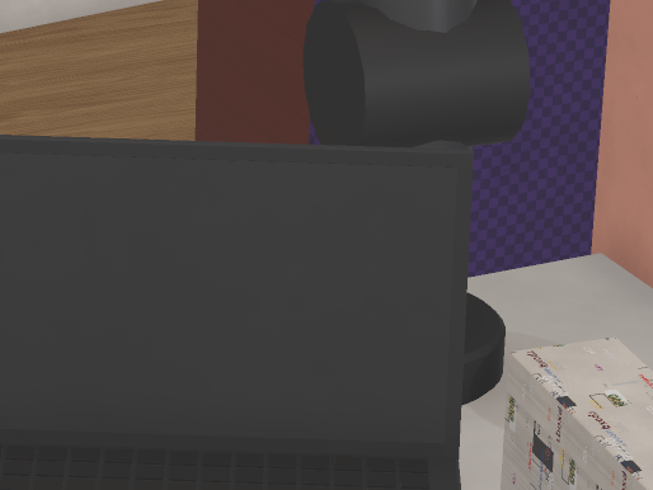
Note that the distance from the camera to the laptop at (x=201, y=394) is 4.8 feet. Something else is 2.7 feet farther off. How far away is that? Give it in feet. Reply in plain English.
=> That would be 7.5 feet.
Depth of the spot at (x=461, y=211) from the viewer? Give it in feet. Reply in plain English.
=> The spot at (x=461, y=211) is at a depth of 4.7 feet.
